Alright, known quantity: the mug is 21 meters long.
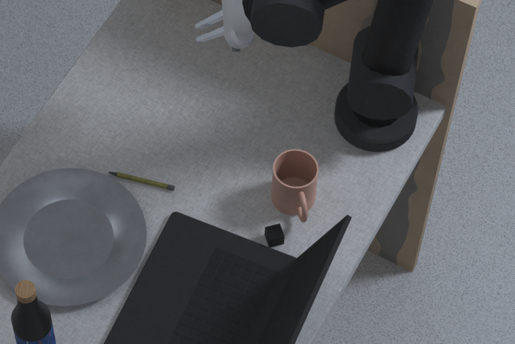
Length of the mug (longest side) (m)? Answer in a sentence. It looks closer to 0.11 meters, so I'd double-check that 21 meters.
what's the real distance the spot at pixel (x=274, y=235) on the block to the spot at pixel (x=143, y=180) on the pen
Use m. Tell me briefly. Close to 0.25 meters.
